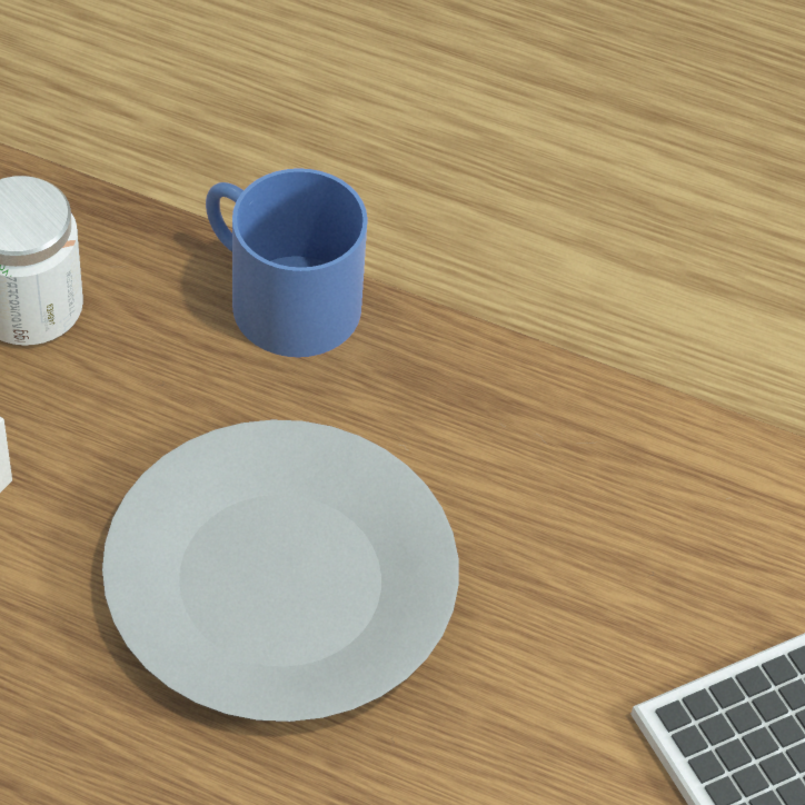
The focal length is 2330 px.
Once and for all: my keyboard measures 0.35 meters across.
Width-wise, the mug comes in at 0.09 meters.
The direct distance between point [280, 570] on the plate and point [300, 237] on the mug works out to 0.26 meters.
